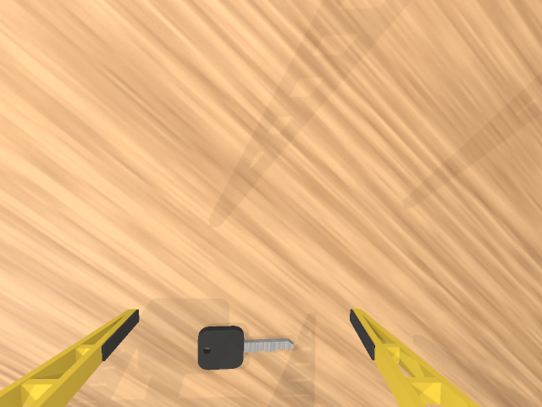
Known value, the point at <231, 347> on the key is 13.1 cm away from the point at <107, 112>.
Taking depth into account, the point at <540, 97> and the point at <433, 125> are 5.8 cm apart.
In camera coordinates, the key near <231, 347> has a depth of 18.1 cm.
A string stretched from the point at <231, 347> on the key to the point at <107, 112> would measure 13.1 cm.
